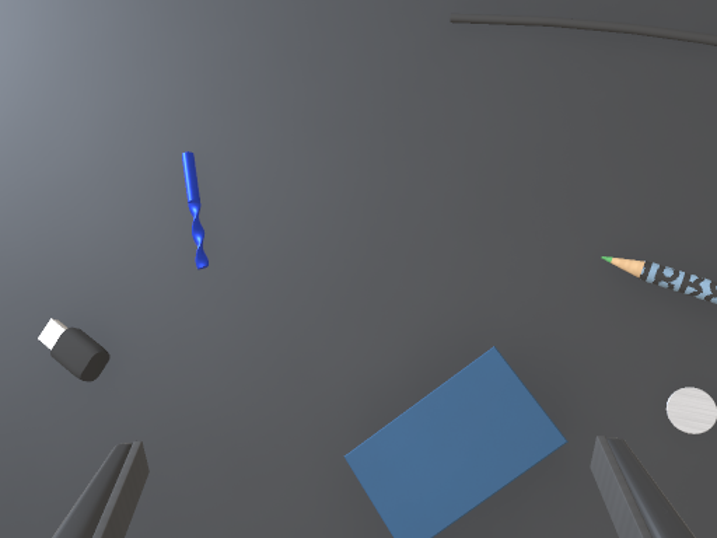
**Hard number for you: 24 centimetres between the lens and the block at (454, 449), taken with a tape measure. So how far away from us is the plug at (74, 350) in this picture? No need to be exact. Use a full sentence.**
Seen from the camera, the plug at (74, 350) lies at a depth of 32 centimetres.

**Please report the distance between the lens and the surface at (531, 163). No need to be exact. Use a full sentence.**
The z-distance from the camera to the surface at (531, 163) is 29 centimetres.

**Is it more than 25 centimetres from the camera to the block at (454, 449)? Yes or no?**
No.

